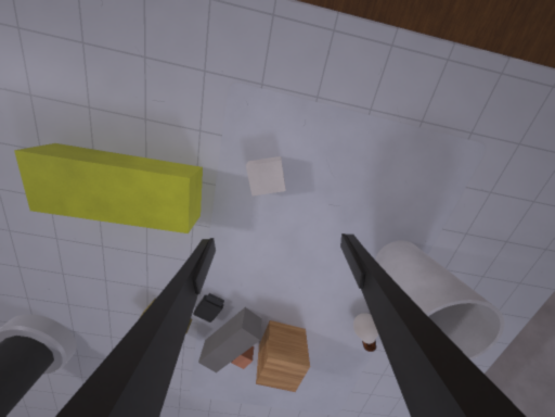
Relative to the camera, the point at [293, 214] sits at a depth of 25.3 cm.
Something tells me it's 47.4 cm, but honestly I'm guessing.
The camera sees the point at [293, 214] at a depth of 25.3 cm.
